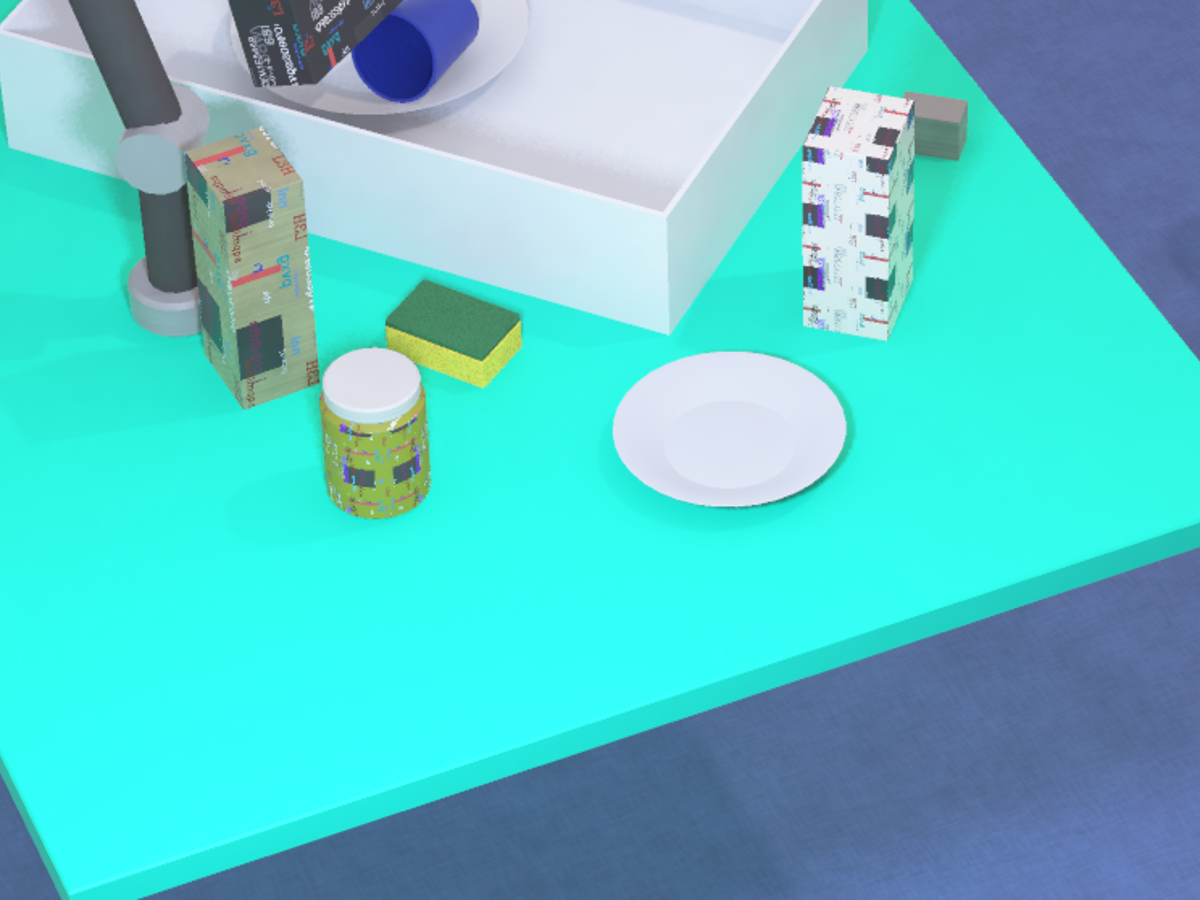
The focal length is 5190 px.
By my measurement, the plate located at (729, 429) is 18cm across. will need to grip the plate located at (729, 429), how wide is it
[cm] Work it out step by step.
True span = 18.0 cm (your figure)
So the width is 18.0 cm.
